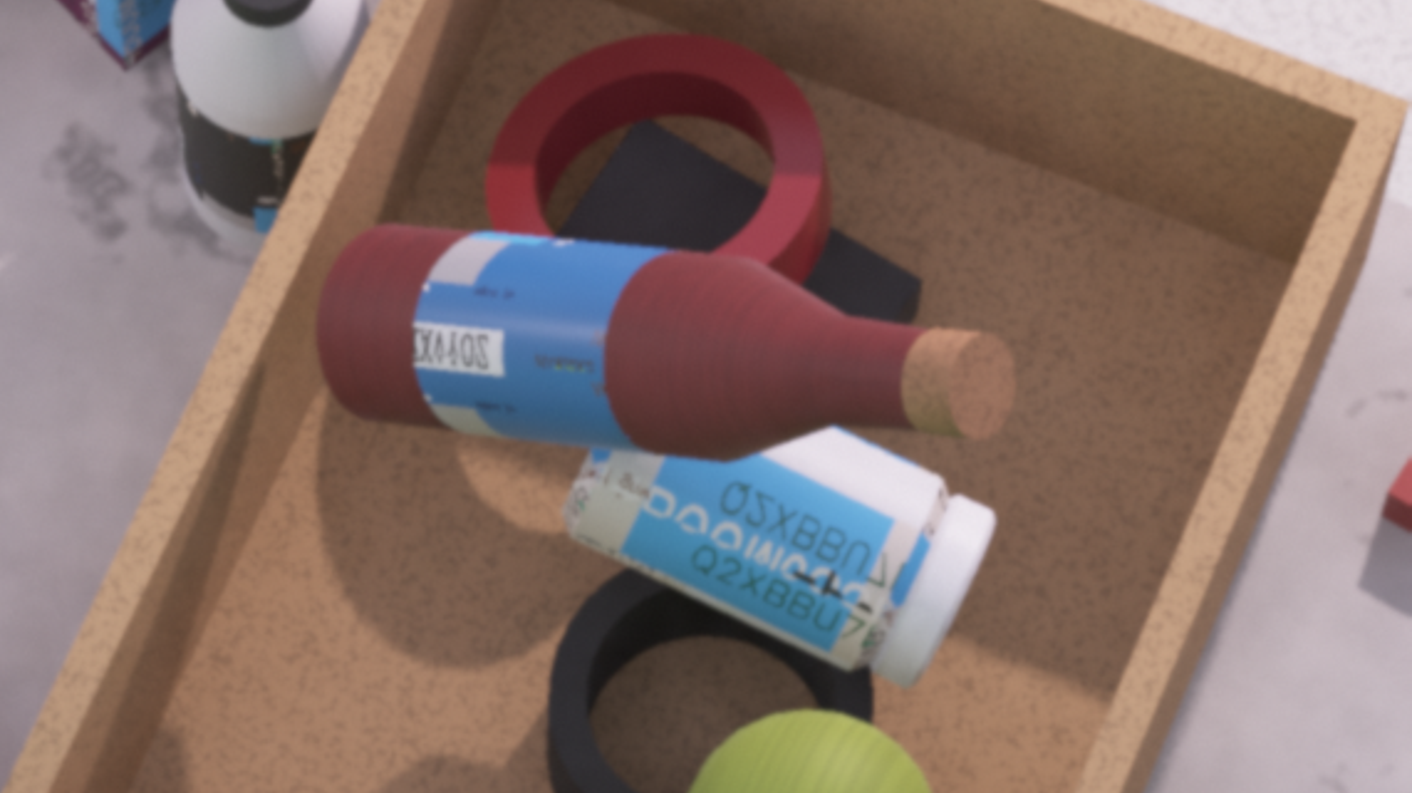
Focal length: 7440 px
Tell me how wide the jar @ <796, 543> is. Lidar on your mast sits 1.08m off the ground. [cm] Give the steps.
Distance ~ 222.1 cm
Opposite edges: (733, 612), (820, 431)
Size in pixels = sqrt((820 - 733)**2 + (612 - 431)**2) = 201 px
Actual size = distance * size in pixels / focal length = 222.1 * 201 / 7440 = 6.0 cm
